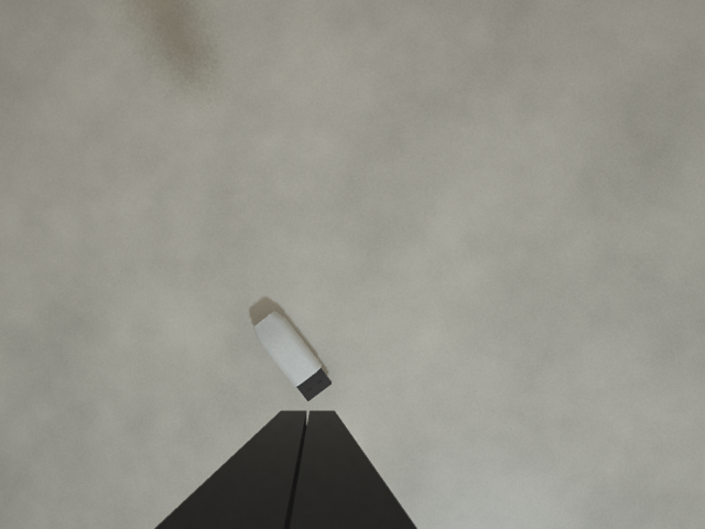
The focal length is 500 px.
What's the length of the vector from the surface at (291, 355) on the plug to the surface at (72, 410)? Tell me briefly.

approx 4.4 inches

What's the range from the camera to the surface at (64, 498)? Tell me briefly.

The surface at (64, 498) sits about 9.3 inches away.

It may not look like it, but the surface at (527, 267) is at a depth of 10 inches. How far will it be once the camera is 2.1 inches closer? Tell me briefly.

That would be 7.9 inches.

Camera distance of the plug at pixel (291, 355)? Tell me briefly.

The camera is 9.6 inches from the plug at pixel (291, 355).

